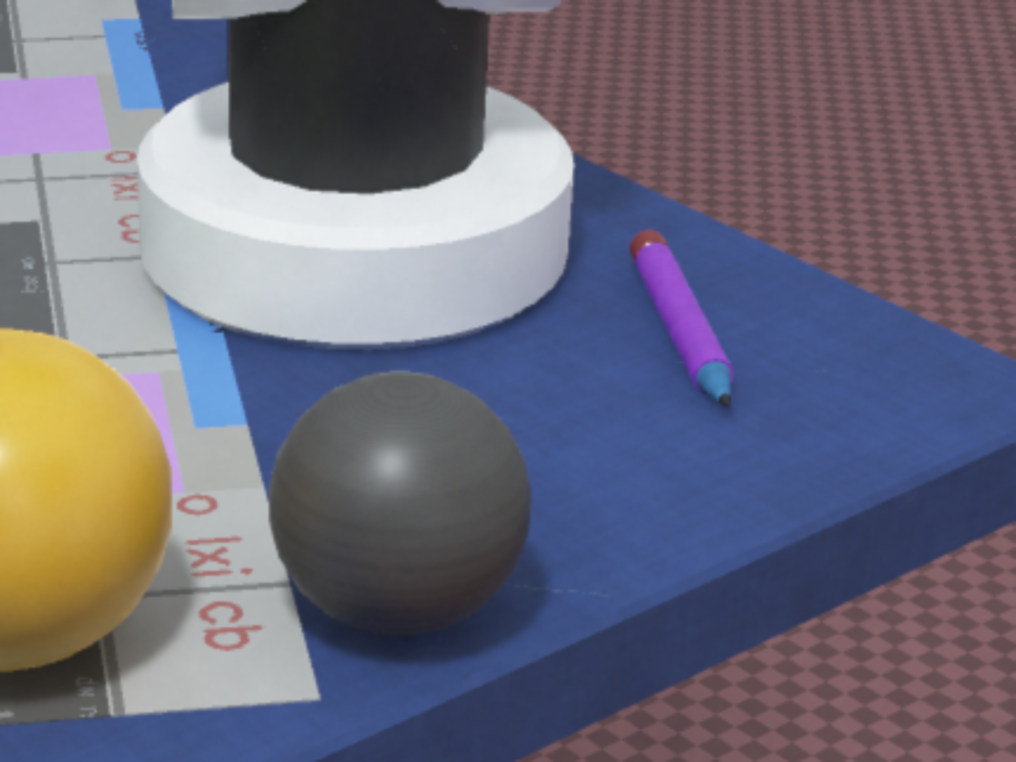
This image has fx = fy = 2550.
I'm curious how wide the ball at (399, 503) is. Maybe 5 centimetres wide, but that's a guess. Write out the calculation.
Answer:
Distance from the camera ≈ 53.8 cm
Opposite edges: (269, 504), (529, 504)
Span in pixels = 529 − 269 = 260 px
Real span = distance from the camera × span in pixels / focal length = 53.8 × 260 / 2550 = 5.5 cm
